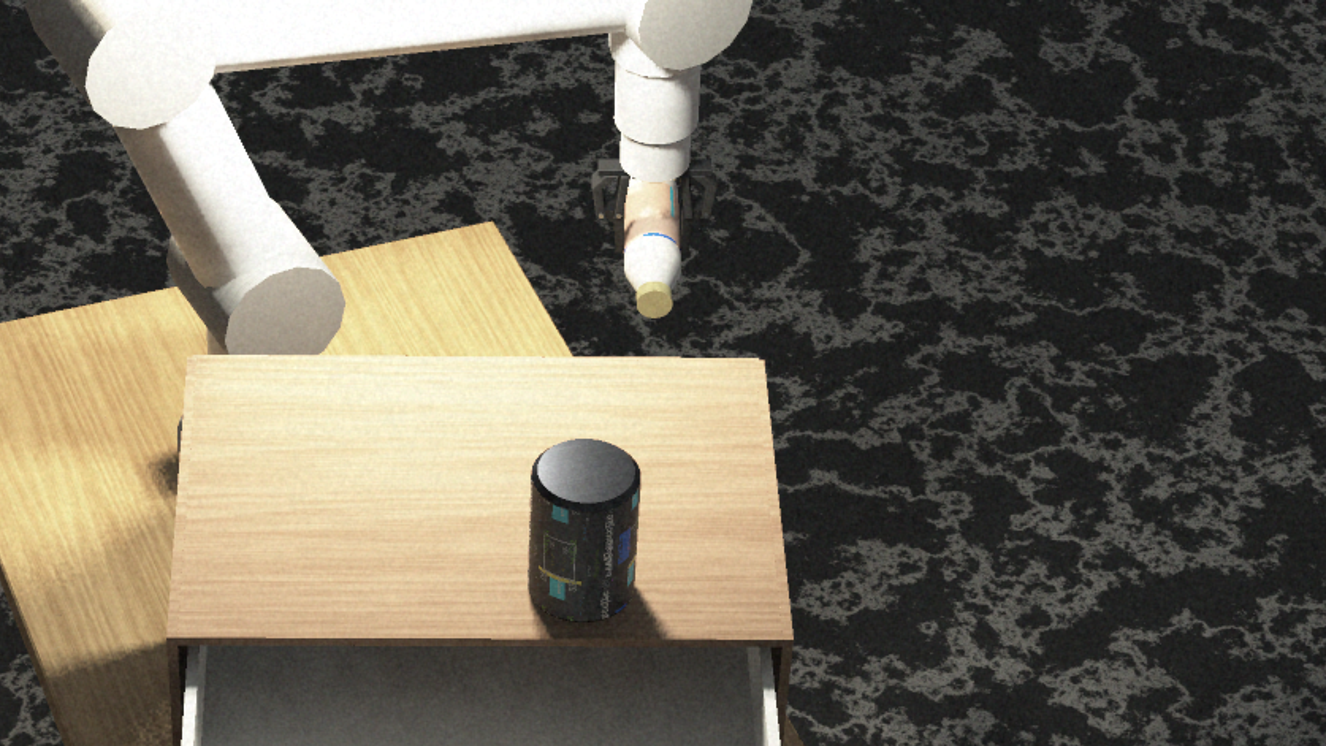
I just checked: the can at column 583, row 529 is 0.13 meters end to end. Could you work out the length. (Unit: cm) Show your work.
True size = 13.0 cm (your figure)
There's nothing to calculate: the length is 13.0 cm.
